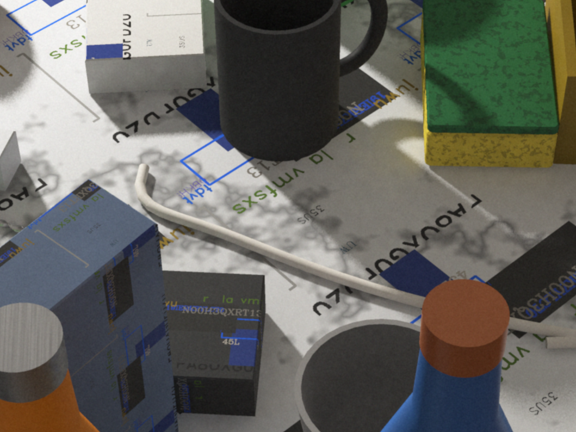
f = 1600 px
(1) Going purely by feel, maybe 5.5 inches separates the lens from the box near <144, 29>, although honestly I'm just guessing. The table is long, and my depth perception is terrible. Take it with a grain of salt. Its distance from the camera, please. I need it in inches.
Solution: The box near <144, 29> sits about 37.7 inches away.
